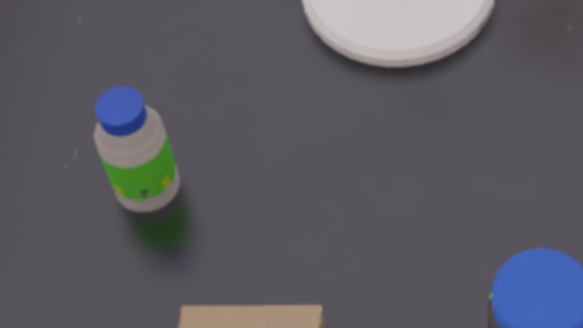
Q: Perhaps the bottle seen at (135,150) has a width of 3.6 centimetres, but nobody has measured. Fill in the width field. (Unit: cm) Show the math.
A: Depth ≈ 90.5 cm
Edge pixels: (103, 160), (167, 136)
Span in the image = sqrt((167 - 103)^2 + (160 - 136)^2) = 68 px
Focal length ≈ 1400 px
Real span = depth * span in the image / focal length = 90.5 * 68 / 1400 = 4.4 cm
